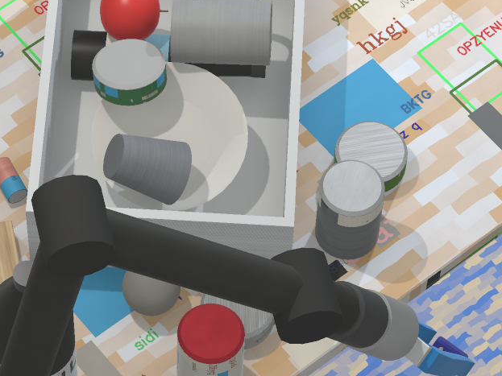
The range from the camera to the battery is 3.1m.
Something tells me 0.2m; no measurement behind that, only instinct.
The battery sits 3.1m from the camera.
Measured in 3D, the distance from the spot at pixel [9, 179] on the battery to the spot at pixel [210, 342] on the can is 0.4m.
